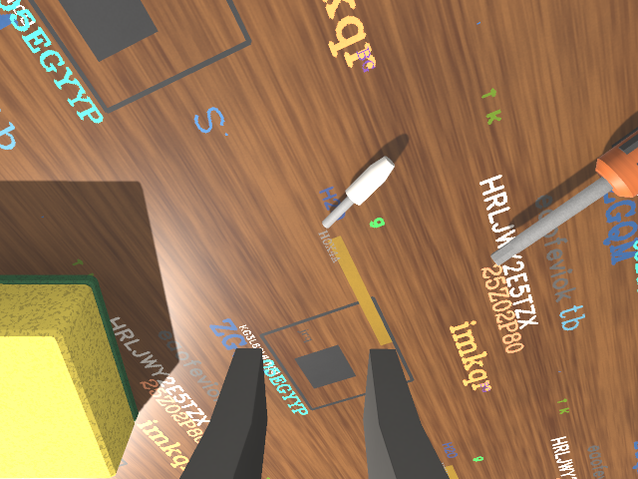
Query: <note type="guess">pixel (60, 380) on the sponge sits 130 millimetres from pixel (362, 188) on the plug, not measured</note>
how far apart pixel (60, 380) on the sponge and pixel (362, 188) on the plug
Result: 154 millimetres
